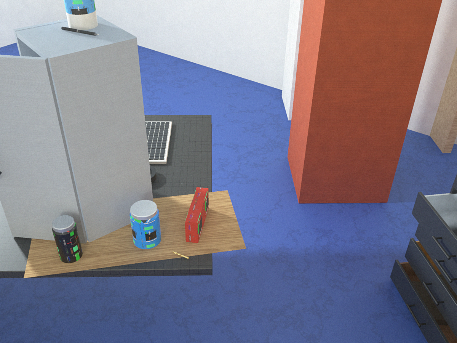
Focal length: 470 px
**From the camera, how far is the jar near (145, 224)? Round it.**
132 centimetres.

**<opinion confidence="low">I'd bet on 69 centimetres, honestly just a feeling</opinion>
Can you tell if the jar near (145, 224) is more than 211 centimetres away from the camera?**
No.

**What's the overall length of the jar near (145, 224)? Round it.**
15 centimetres.

